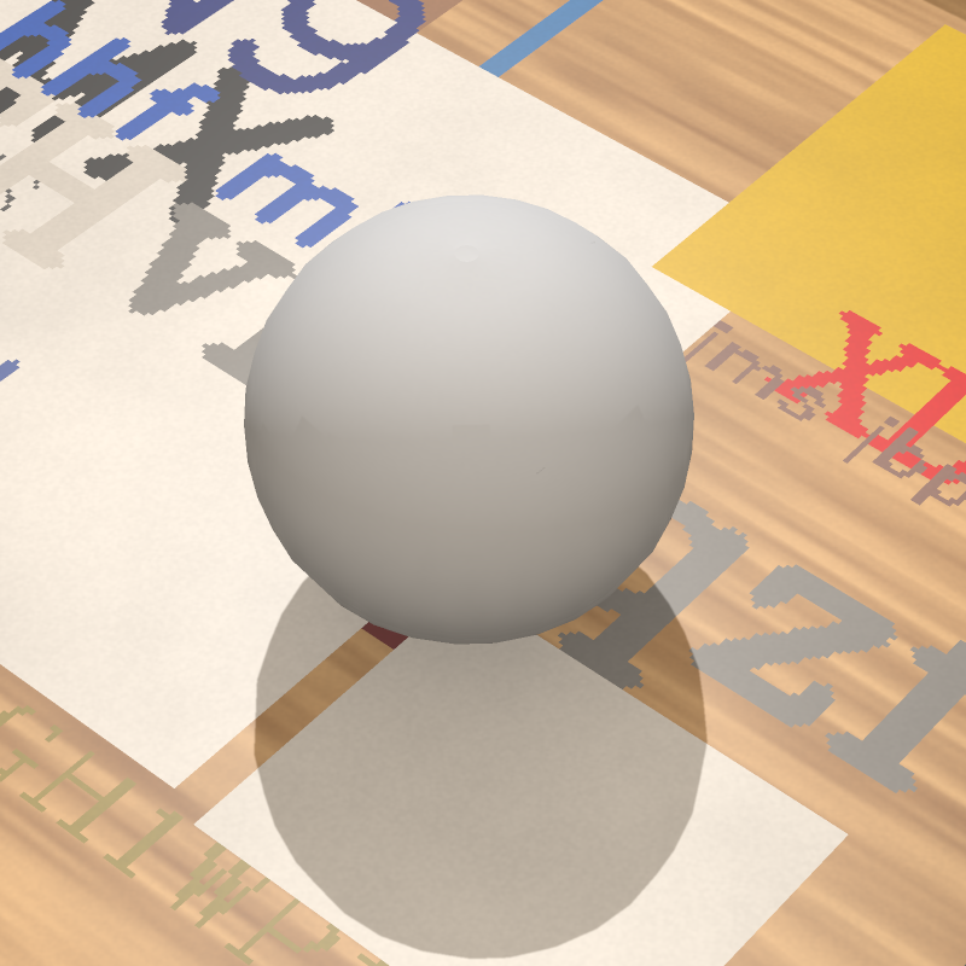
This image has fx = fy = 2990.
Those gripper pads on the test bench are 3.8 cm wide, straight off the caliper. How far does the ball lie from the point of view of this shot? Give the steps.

Physical span ≈ 5.1 cm
Edge pixels: (244, 420), (693, 420)
Span in pixels = 693 - 244 = 449 px
Distance = focal length * physical span / span in pixels = 2990 * 5.1 / 449 = 34.0 cm
